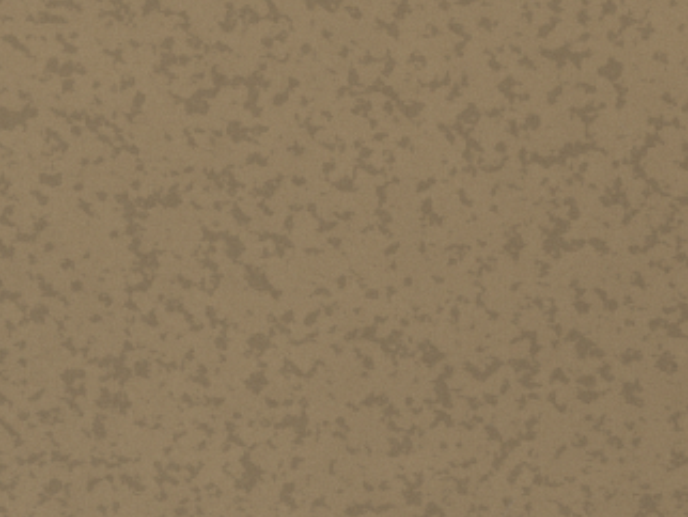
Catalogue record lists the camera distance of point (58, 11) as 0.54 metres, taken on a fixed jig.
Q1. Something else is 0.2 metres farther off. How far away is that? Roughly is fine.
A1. That would be 0.74 metres.

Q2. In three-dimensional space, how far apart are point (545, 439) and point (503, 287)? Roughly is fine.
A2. 0.03 metres

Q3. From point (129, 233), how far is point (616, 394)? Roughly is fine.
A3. It comes to 0.09 metres.

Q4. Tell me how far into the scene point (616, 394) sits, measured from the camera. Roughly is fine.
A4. It's 0.57 metres away.

